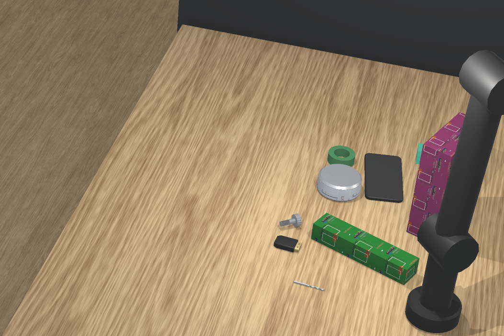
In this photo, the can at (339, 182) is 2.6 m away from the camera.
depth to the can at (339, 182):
2.6 m
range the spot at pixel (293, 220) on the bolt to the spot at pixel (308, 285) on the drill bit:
0.2 m
